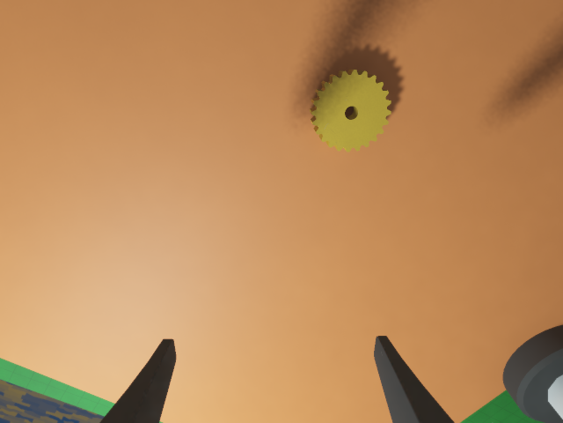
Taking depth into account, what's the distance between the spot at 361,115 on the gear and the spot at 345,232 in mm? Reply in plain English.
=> Close to 74 millimetres.
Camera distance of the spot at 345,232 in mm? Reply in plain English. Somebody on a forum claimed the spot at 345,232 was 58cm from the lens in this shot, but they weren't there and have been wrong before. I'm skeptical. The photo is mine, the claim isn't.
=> Around 212 millimetres.
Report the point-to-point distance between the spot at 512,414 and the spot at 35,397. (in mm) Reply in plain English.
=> 1901 millimetres
